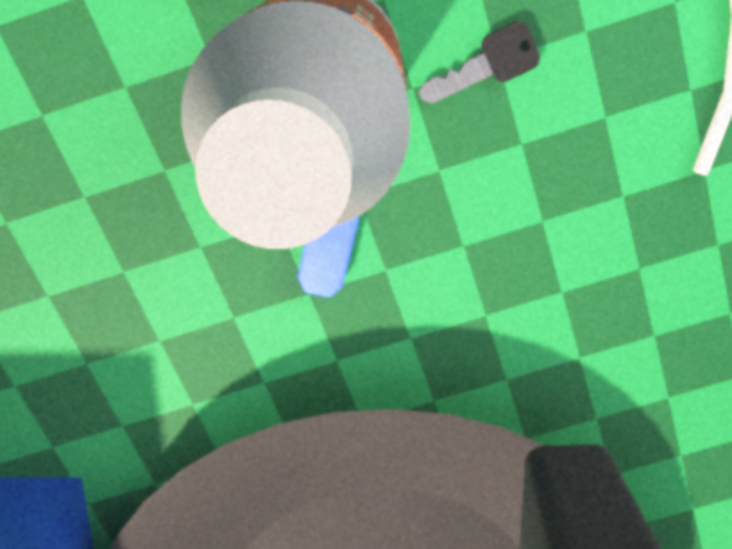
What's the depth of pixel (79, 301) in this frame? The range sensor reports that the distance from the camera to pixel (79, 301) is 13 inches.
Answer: 13 inches
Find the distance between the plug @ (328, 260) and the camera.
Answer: 12.3 inches
